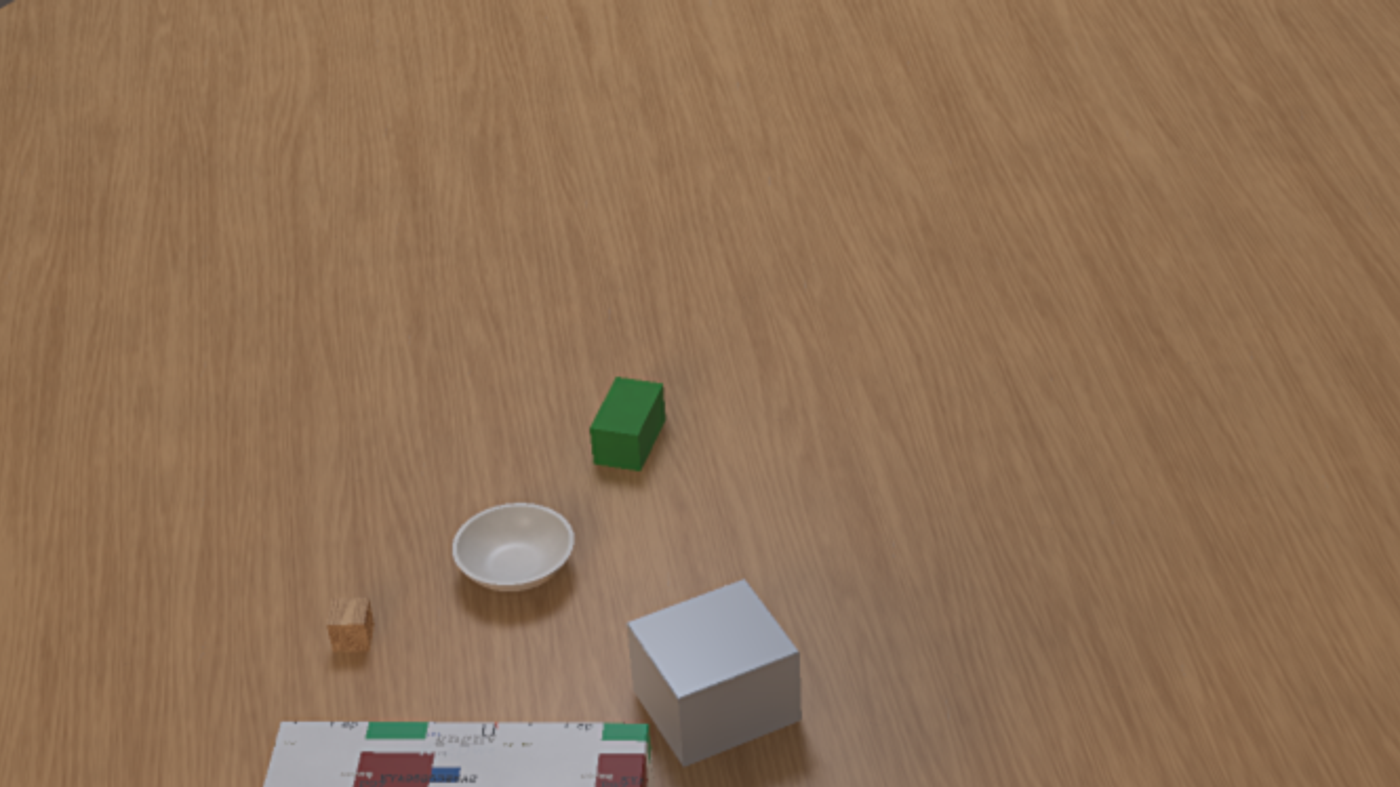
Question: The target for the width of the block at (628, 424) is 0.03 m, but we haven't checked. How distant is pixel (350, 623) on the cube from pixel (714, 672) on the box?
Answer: 0.27 m

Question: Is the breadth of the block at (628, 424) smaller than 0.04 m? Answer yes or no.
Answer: no

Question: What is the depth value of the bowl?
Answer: 1.64 m

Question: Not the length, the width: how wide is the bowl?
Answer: 0.08 m

